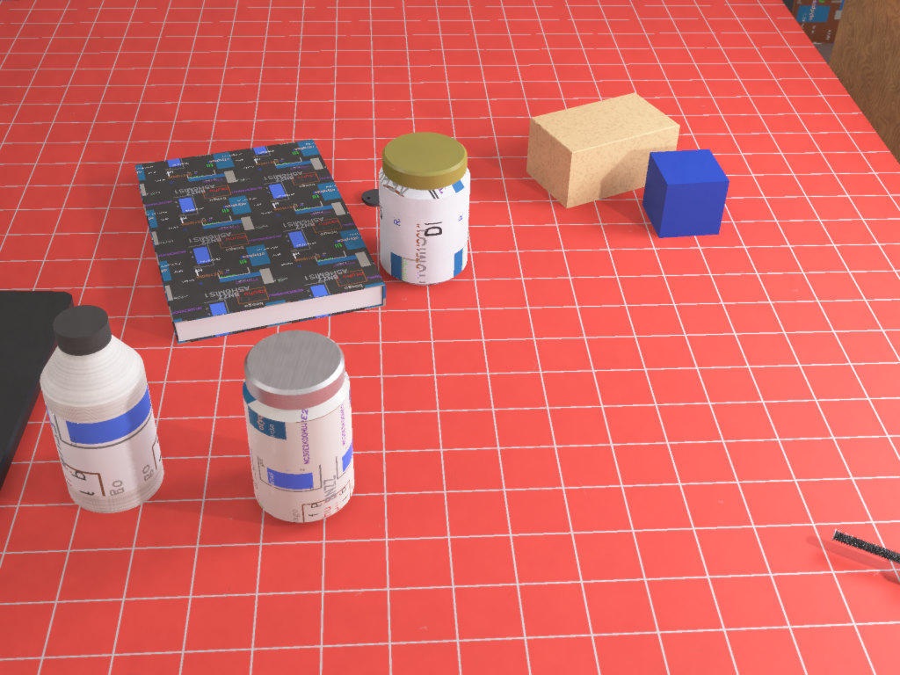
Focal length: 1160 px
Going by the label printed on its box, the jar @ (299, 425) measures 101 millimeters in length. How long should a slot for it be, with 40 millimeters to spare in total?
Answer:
141 millimeters
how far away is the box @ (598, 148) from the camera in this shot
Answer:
Around 834 millimeters
